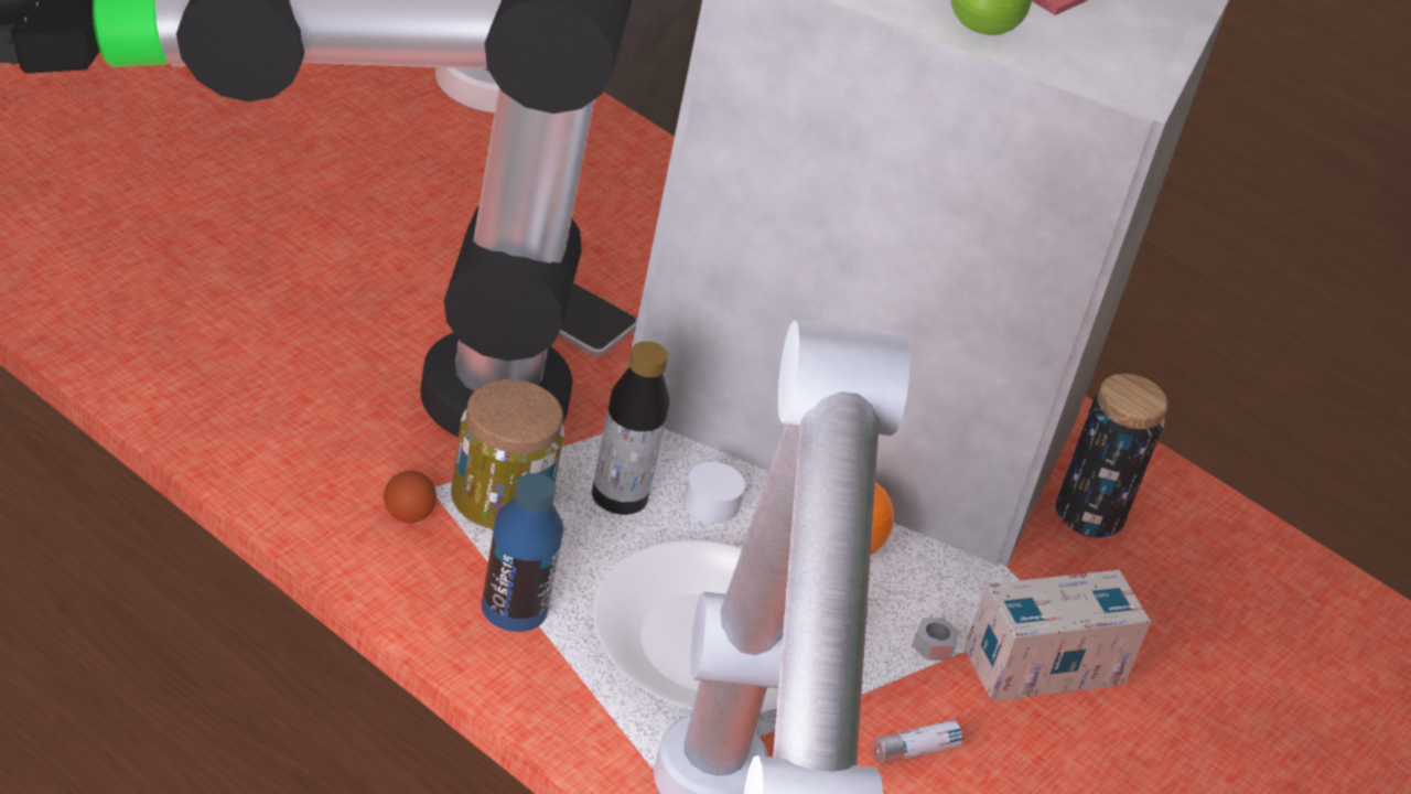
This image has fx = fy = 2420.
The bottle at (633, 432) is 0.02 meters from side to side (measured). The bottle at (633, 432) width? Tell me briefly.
The stated value is 0.02 meters.
